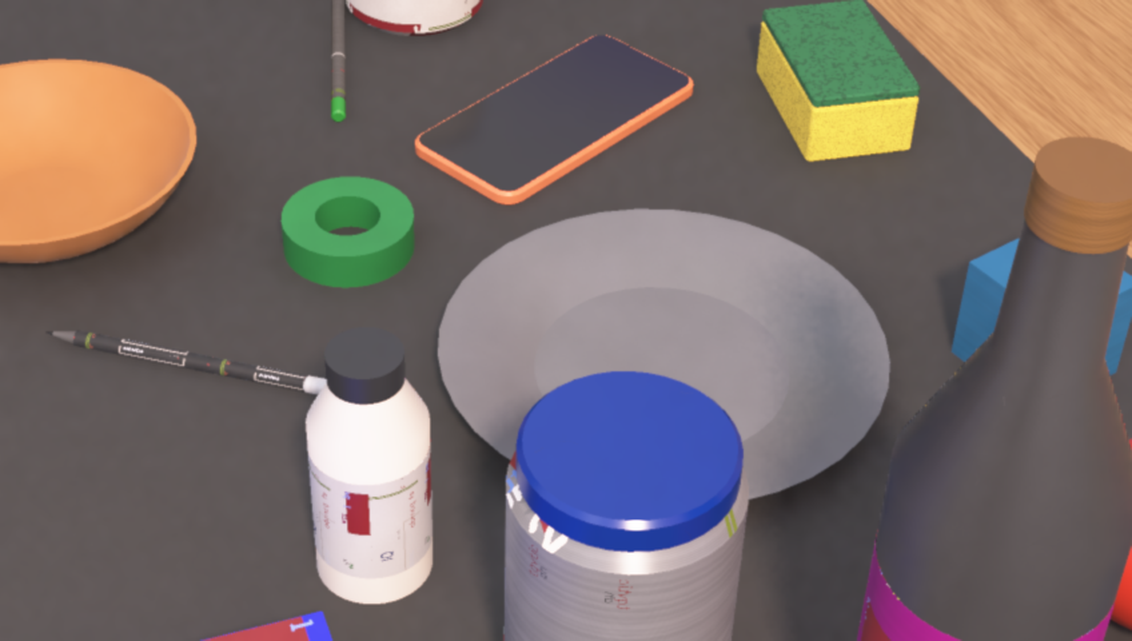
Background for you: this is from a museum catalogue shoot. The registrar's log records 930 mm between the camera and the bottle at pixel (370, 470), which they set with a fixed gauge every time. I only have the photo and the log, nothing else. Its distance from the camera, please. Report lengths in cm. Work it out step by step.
Depth ≈ 93.0 cm (your figure)
No estimate is needed, so the answer is 93.0 cm.
